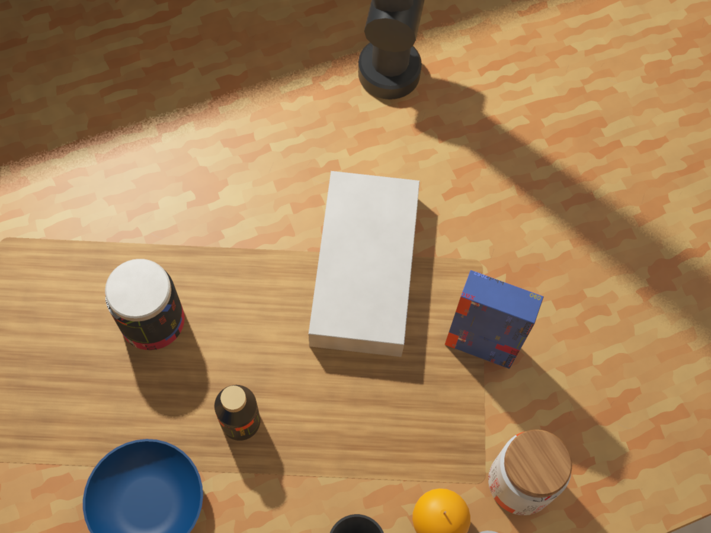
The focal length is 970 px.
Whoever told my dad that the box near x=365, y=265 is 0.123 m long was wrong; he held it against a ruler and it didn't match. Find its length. 0.253 m
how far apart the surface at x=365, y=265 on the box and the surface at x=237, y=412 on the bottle 0.274 m
